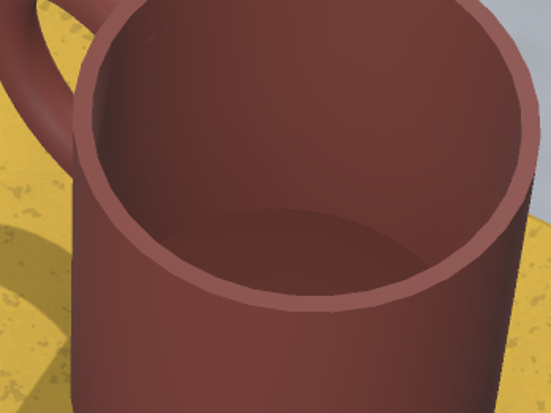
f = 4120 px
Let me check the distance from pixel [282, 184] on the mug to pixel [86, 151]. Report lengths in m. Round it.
0.09 m.
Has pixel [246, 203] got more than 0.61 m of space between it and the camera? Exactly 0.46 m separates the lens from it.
No.
